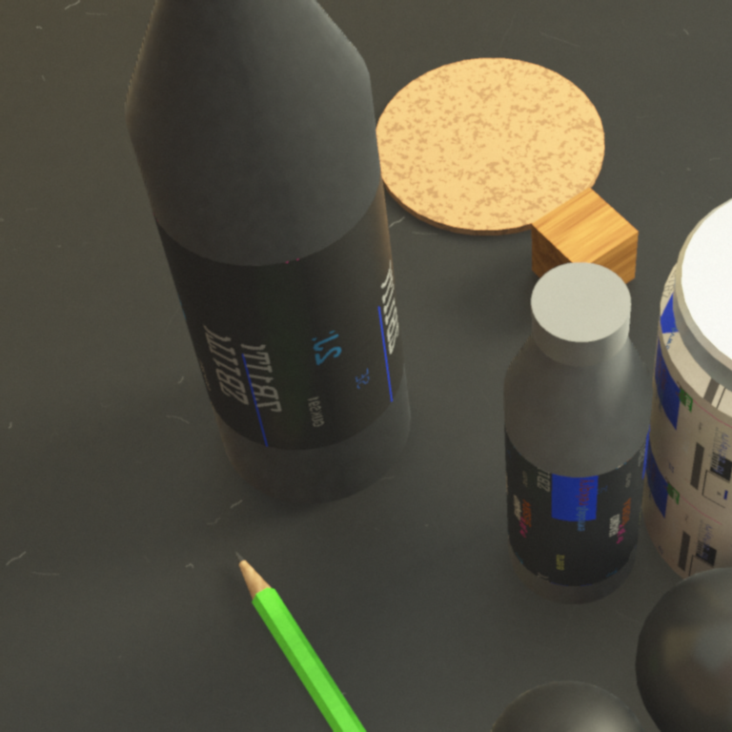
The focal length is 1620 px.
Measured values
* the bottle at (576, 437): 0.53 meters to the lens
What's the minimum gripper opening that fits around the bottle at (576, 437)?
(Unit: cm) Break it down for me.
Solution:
Distance = 53.0 cm (given)
Opposite edges: (504, 433), (648, 433)
Size in the image = 648 - 504 = 144 px
Physical size = distance · size in the image / focal length = 53.0 · 144 / 1620 = 4.7 cm
